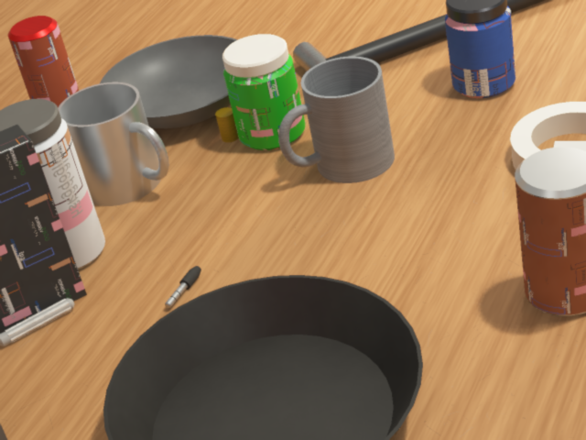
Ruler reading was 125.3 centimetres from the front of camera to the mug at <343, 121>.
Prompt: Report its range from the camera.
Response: 125.3 centimetres

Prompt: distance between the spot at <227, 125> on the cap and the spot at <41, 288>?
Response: Approximately 32.3 centimetres

